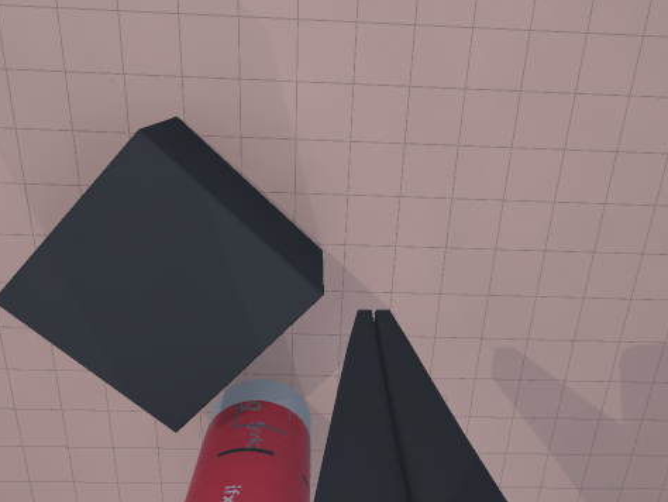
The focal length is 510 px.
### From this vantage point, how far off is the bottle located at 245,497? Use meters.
Approx. 0.158 m.

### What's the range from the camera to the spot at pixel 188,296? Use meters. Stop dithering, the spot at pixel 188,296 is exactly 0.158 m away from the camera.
0.158 m.

